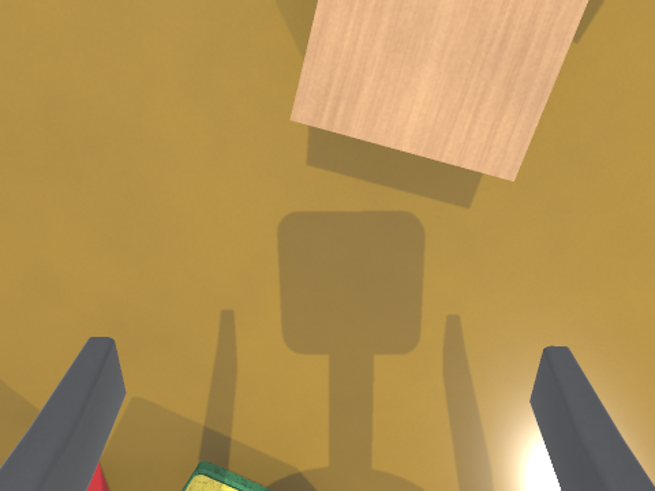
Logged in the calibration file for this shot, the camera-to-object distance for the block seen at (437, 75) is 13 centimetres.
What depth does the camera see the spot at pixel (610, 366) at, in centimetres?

The camera is 21.7cm from the spot at pixel (610, 366).

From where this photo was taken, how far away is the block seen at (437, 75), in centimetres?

13cm from the camera.

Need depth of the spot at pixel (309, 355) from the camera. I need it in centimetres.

22.4cm.

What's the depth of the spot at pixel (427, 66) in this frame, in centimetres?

It's 12.9cm away.

